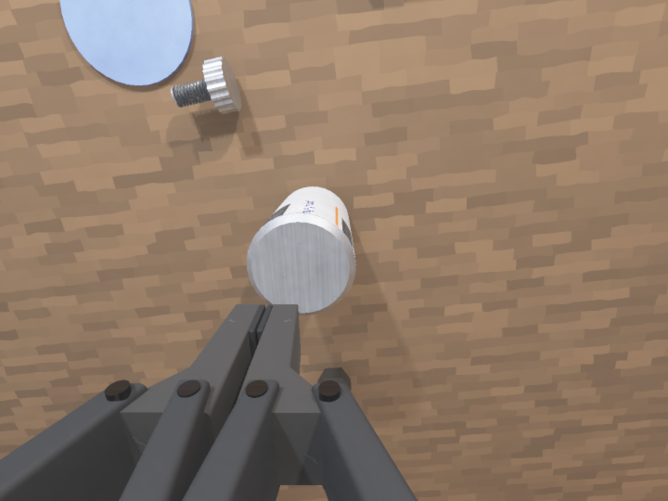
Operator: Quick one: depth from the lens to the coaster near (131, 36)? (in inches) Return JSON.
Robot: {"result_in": 10.2}
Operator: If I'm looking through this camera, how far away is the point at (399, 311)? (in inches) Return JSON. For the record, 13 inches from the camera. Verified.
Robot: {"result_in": 13}
